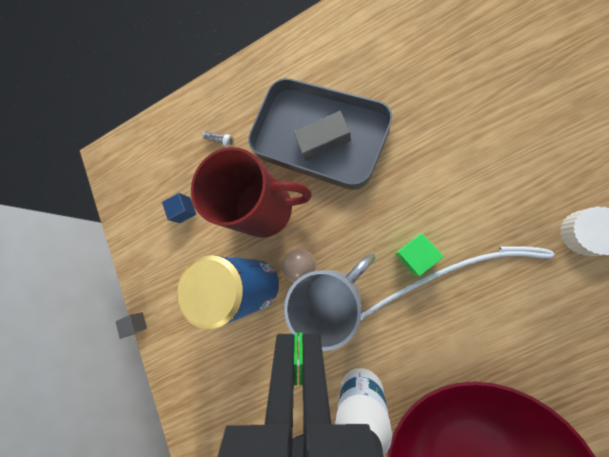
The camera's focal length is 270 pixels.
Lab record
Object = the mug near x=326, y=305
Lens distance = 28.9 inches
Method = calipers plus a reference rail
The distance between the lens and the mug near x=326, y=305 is 28.9 inches.
